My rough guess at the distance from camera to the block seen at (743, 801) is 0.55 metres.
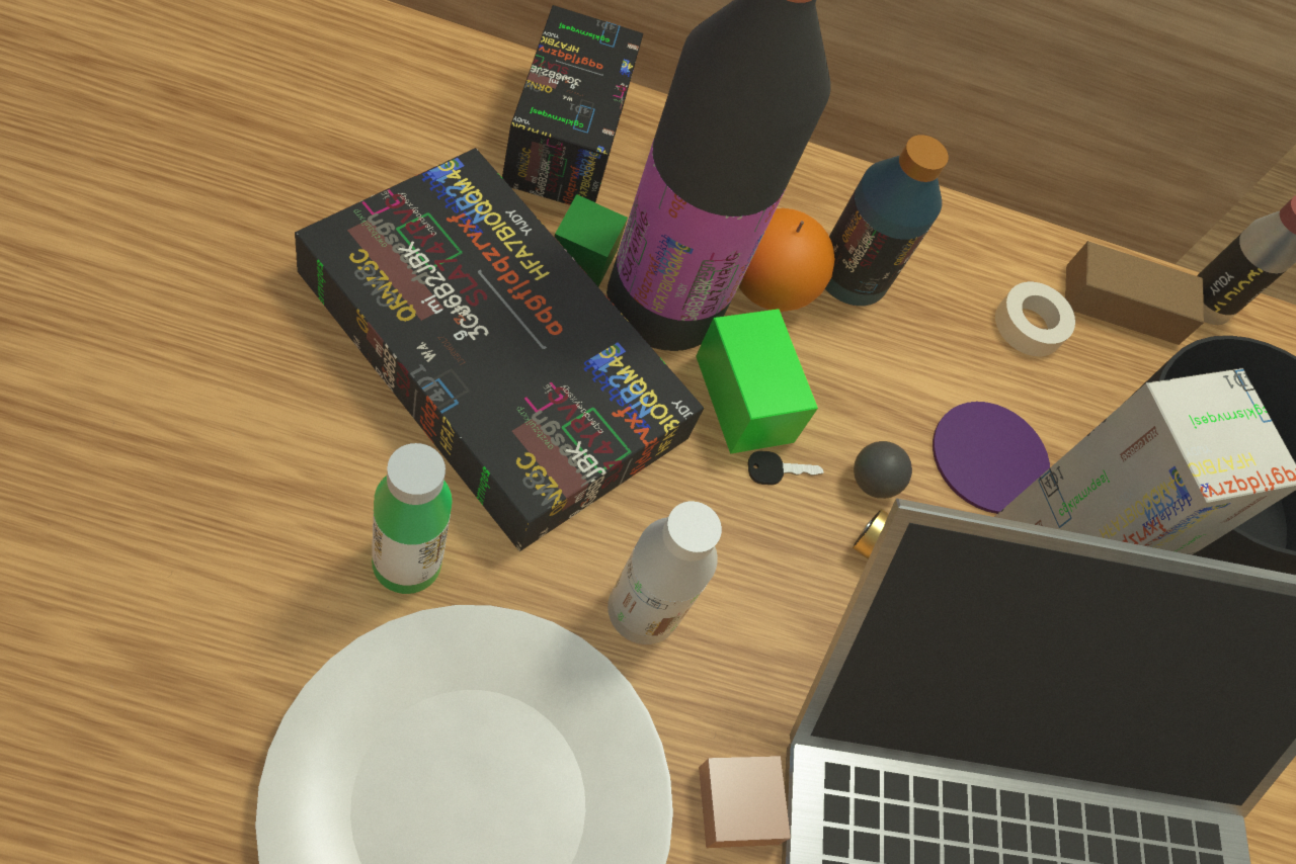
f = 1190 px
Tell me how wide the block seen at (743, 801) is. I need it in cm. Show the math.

Depth: about 69.0 cm
Endpoints: (702, 805), (784, 797)
Apparent span = sqrt((784 - 702)^2 + (805 - 797)^2) = 82 px
Physical span = depth * apparent span / focal length = 69.0 * 82 / 1190 = 4.8 cm
